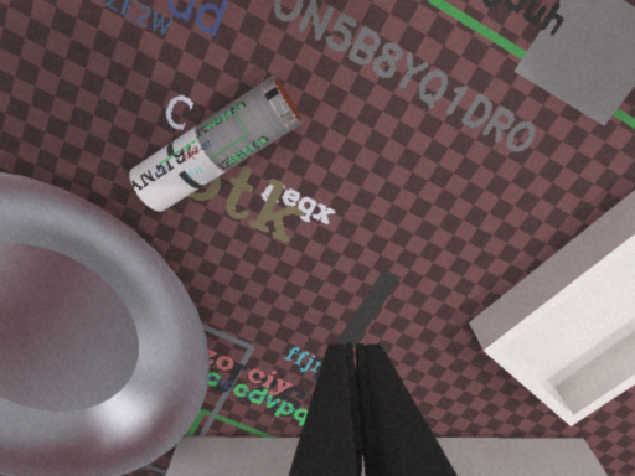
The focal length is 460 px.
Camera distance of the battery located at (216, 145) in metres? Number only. 0.174
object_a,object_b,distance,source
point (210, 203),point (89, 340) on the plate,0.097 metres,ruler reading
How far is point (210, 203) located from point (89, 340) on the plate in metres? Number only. 0.097
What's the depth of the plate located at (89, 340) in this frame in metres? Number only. 0.231
